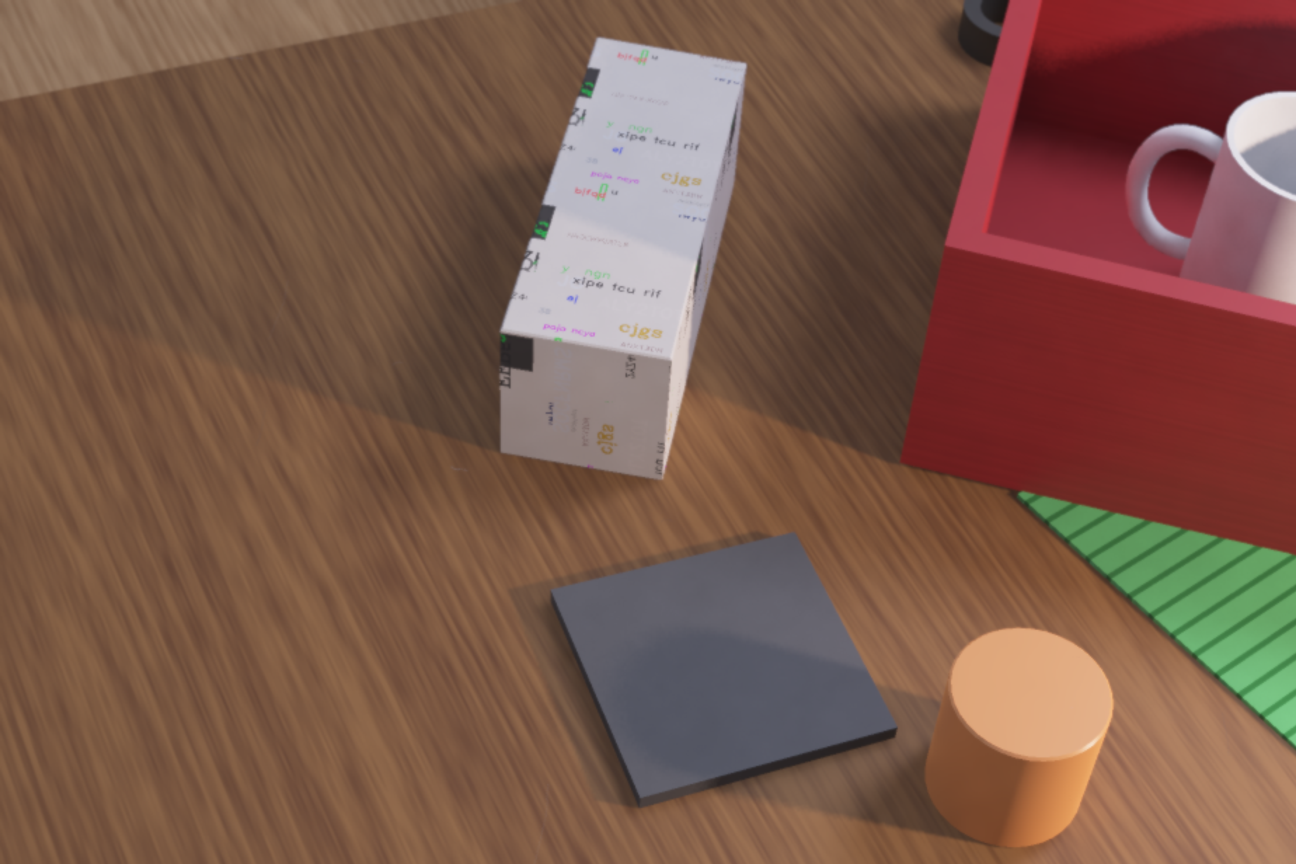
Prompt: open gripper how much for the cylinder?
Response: ~58 millimetres

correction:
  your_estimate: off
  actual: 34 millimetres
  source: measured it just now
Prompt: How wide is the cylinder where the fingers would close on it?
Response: 34 millimetres

